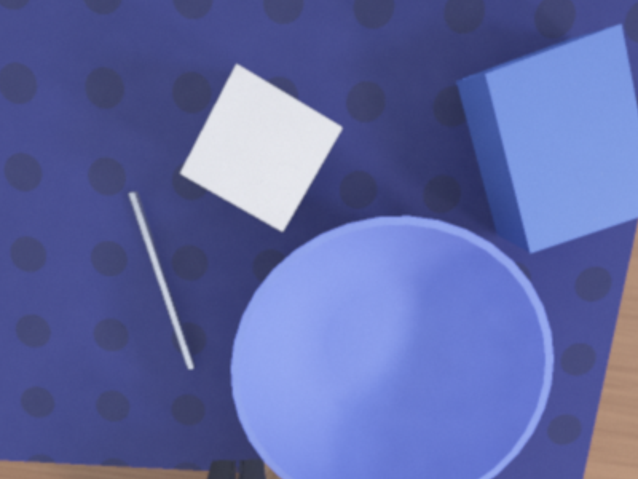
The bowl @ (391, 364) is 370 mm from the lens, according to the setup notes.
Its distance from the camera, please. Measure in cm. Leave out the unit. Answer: 37
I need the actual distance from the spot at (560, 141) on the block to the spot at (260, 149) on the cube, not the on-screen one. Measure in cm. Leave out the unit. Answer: 14.2
